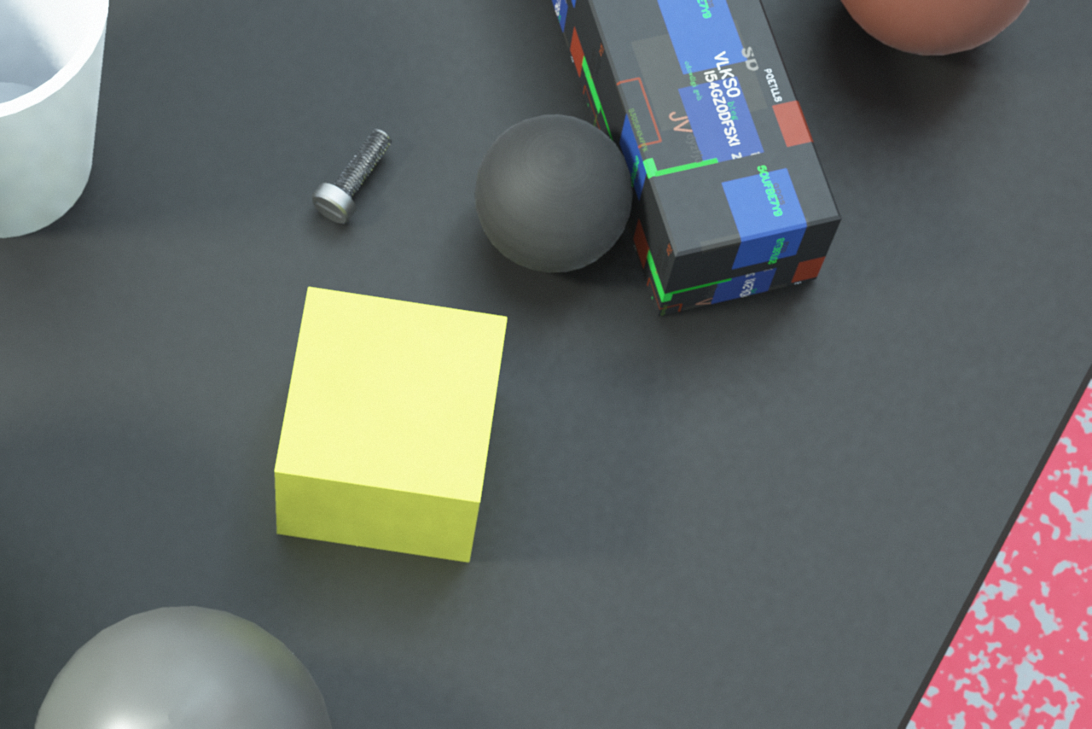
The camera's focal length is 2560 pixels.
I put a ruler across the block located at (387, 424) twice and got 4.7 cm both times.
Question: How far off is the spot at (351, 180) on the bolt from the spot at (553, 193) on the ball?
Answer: Straight line: 5.9 cm.

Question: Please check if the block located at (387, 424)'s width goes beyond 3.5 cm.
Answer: Yes.

